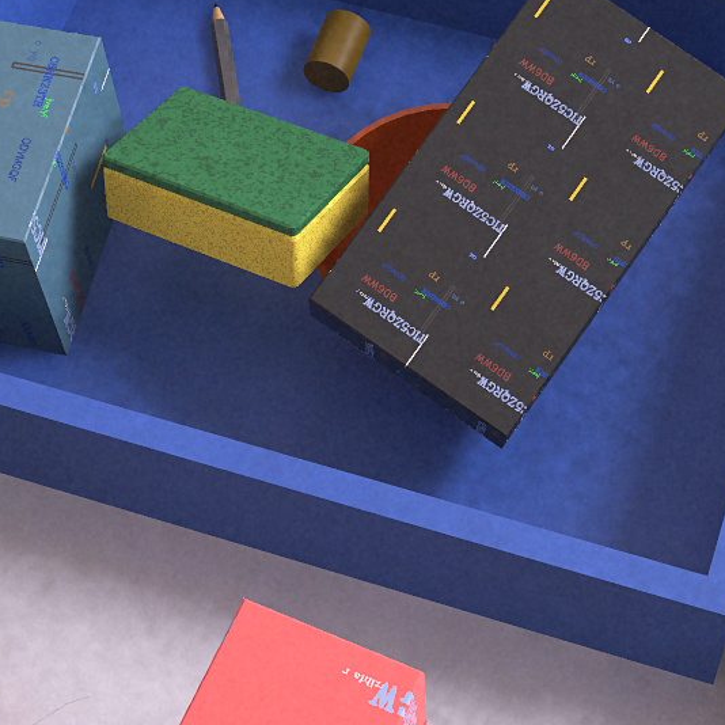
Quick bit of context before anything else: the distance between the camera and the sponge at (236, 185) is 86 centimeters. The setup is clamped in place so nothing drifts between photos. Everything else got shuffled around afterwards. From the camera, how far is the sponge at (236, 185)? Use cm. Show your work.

Distance: about 86.0 cm (given)
Answer: 86.0 cm
